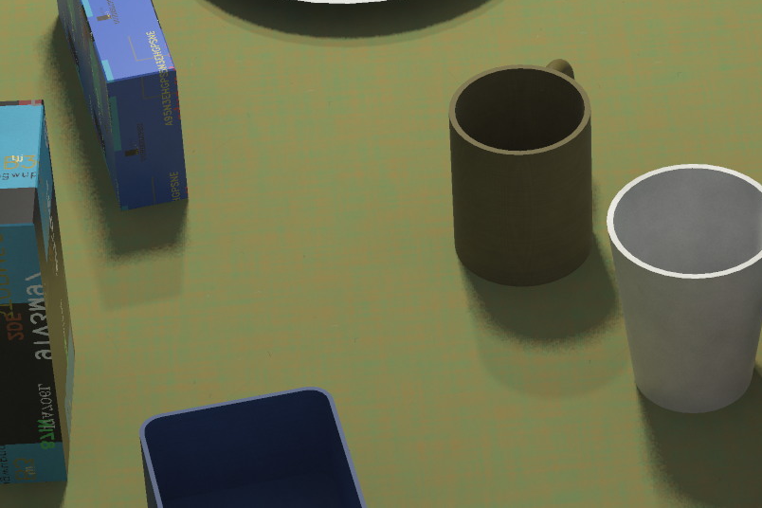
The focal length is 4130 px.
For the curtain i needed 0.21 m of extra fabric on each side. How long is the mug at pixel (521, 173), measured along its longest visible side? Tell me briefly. Maybe 0.11 m.
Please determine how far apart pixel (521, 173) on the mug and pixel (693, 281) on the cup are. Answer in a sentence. It comes to 0.13 m.
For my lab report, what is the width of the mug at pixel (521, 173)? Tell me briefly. Approximately 0.07 m.
